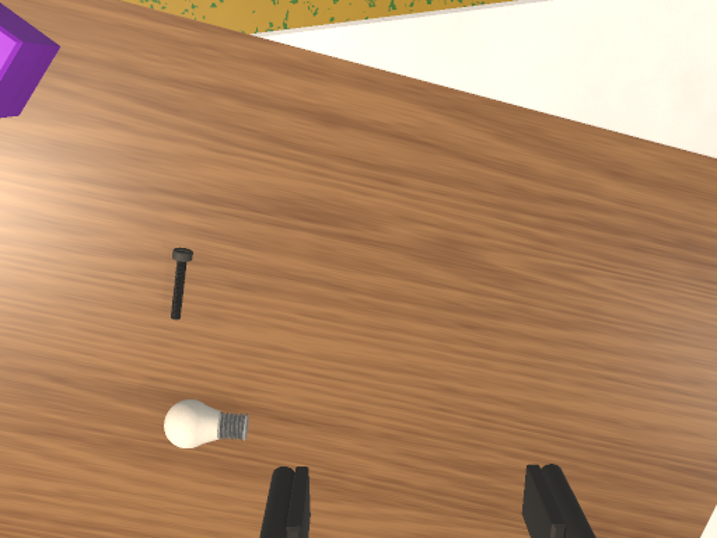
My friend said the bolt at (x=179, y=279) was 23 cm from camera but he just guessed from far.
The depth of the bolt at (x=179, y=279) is 29.6 cm.
